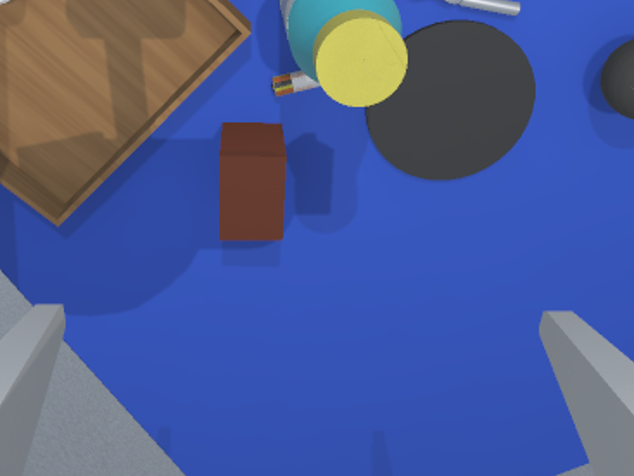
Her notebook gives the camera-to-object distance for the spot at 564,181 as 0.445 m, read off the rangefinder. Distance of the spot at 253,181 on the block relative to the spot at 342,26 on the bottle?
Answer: 0.148 m
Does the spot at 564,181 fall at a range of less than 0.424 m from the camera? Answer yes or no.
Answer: no
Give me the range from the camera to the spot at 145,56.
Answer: 0.37 m
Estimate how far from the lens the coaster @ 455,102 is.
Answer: 0.404 m
